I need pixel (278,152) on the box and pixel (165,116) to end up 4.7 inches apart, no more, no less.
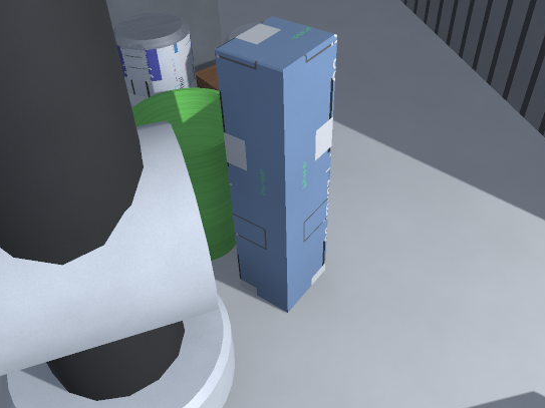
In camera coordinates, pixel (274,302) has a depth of 13.8 inches.
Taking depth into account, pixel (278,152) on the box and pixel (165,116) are 5.2 inches apart.
